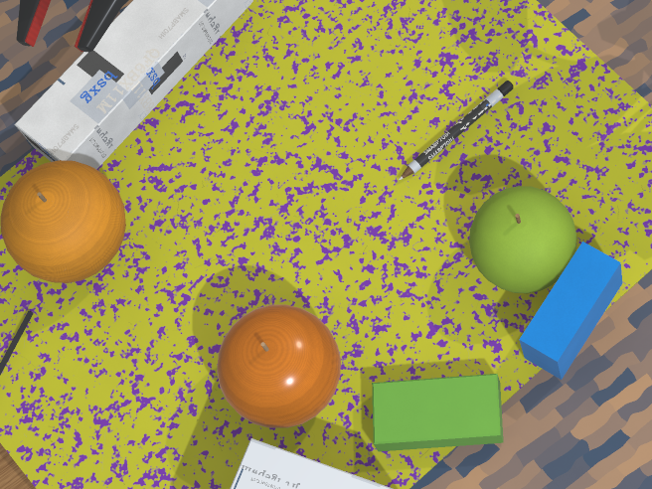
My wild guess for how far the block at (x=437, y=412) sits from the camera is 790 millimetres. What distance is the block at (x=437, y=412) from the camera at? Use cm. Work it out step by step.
Real size ≈ 4.1 cm
Opposite edges: (434, 377), (439, 446)
Apparent size = √((439 − 434)² + (446 − 377)²) = 69 px
Focal length ≈ 1730 px
Depth = focal length × real size / apparent size = 1730 × 4.1 / 69 = 102.8 cm
